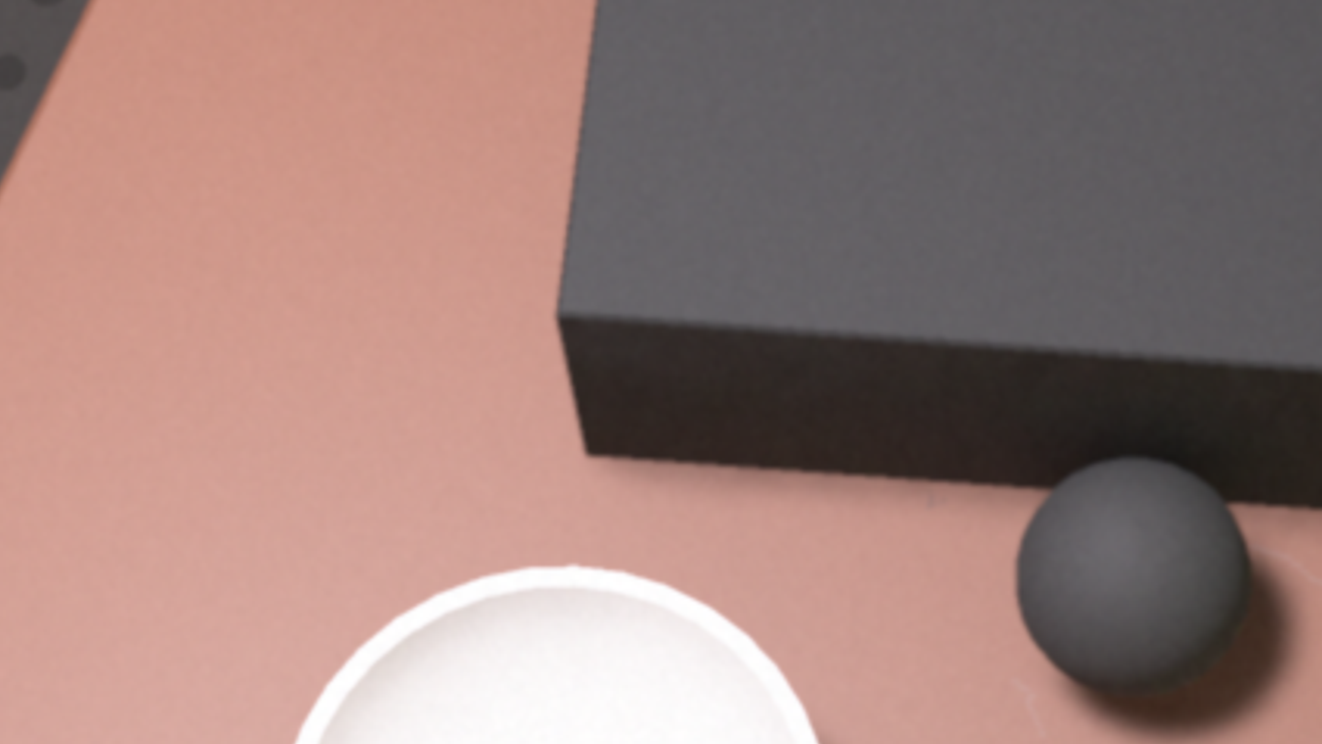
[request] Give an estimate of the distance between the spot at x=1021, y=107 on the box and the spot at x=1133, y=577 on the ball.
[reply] around 86 millimeters
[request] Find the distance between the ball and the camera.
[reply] around 967 millimeters
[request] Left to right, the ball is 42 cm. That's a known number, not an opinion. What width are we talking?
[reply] That 42 cm doesn't fit this picture. I'd estimate 42 millimeters.
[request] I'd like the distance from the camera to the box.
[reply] around 980 millimeters
